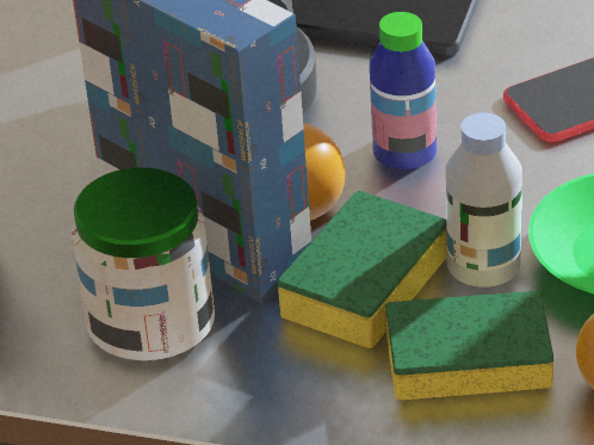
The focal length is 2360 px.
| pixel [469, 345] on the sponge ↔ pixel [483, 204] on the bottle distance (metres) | 0.1 |
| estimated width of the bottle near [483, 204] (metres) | 0.05 |
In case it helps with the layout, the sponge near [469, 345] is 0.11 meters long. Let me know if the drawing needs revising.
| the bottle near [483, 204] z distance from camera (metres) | 1.66 |
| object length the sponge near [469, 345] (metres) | 0.11 |
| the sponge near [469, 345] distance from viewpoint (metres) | 1.62 |
